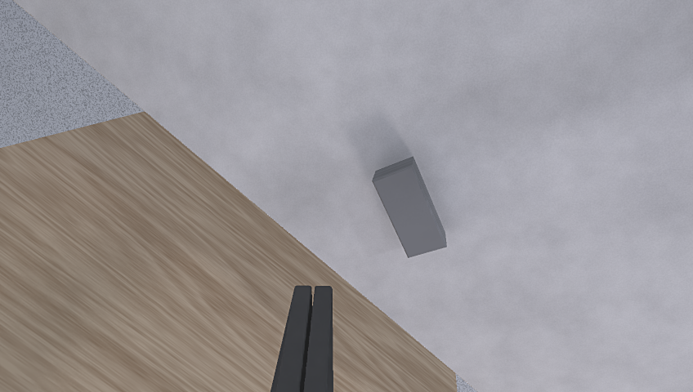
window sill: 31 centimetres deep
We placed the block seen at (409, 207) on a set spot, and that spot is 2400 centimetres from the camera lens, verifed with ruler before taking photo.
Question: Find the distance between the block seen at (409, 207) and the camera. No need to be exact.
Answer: About 24 centimetres, going by the photo. Is 2400 centimetres a typo?

